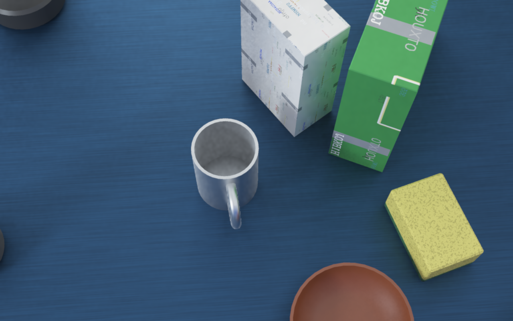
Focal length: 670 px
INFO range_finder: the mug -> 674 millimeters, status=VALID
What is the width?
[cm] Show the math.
Depth: about 67.4 cm (your figure)
Edges: (195, 173), (257, 173)
Span in the image = 257 - 195 = 62 px
True span = depth * span in the image / focal length = 67.4 * 62 / 670 = 6.2 cm
